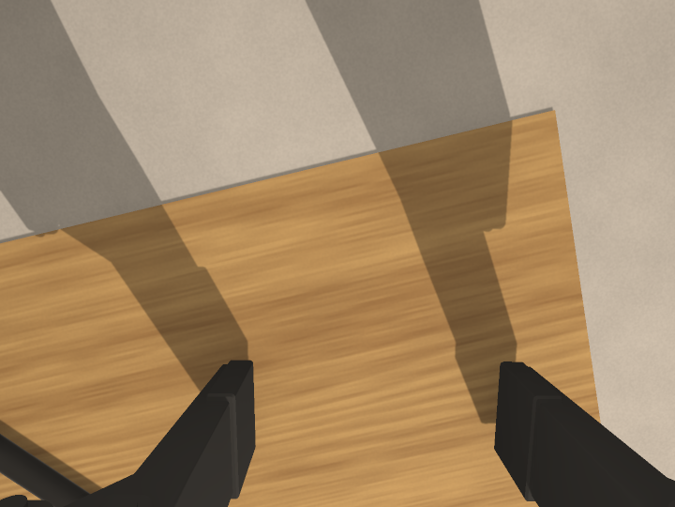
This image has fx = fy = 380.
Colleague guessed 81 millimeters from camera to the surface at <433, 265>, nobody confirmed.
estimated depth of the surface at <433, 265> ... 102 millimeters.
